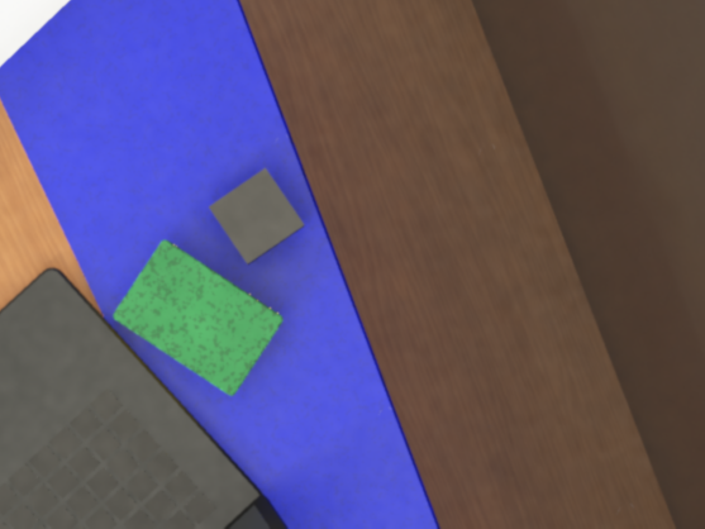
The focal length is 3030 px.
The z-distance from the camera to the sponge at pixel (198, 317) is 2.06m.
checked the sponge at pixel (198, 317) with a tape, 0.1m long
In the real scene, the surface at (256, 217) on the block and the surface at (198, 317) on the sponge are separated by 0.08m, point to point.
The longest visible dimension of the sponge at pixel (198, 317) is 0.1m.
